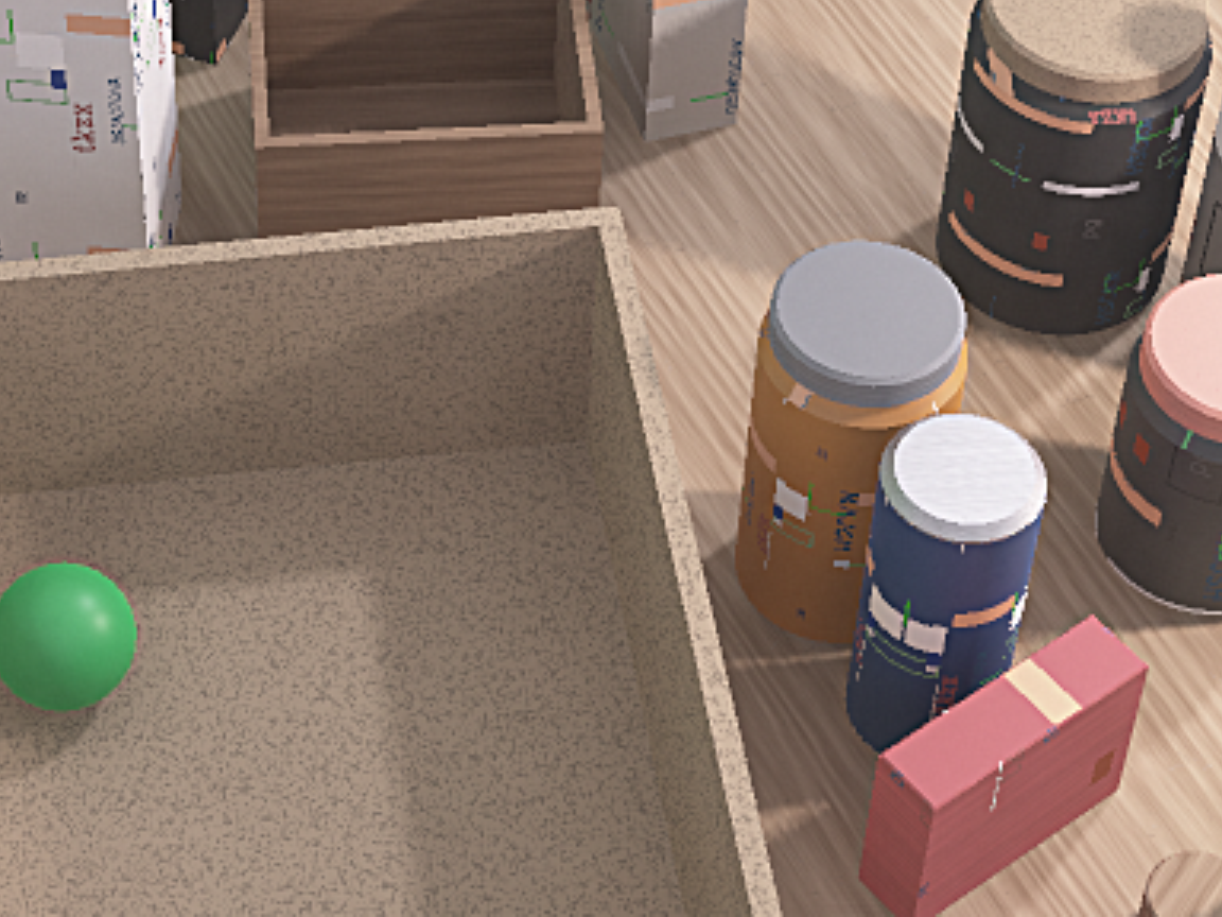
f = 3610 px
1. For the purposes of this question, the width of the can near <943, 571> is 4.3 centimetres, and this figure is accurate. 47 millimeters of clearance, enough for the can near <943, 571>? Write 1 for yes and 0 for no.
1
